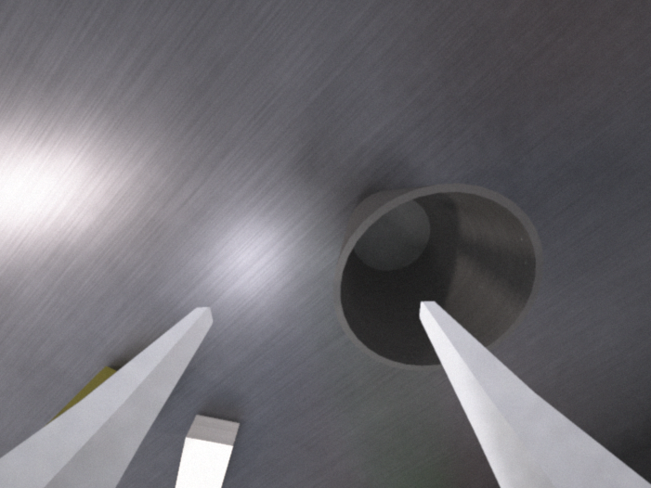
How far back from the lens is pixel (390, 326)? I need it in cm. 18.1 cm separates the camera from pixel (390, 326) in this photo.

18.1

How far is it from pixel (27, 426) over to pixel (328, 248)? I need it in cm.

42.2

